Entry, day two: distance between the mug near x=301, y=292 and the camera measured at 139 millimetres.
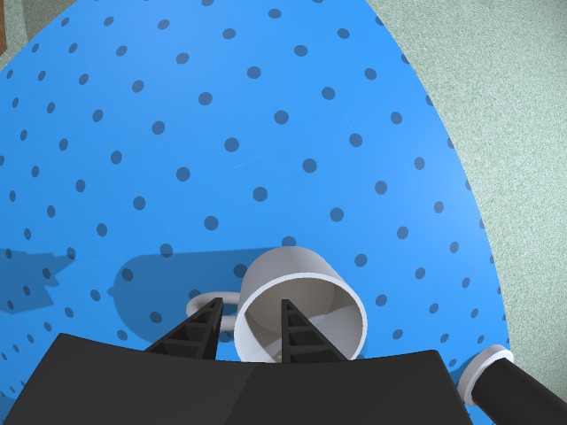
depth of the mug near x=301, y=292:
139 millimetres.
